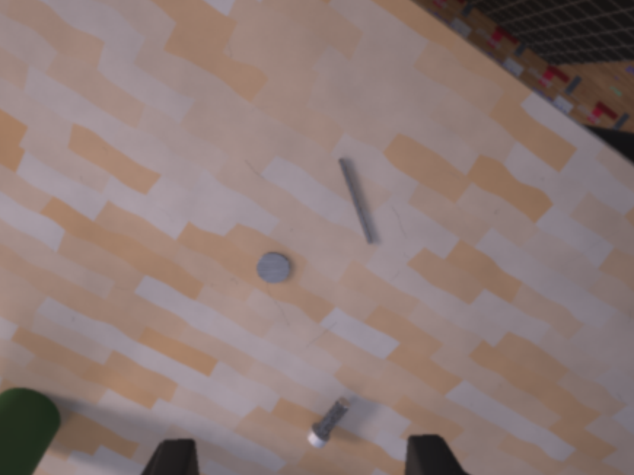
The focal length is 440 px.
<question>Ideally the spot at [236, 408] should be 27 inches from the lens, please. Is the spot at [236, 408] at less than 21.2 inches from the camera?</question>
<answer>yes</answer>
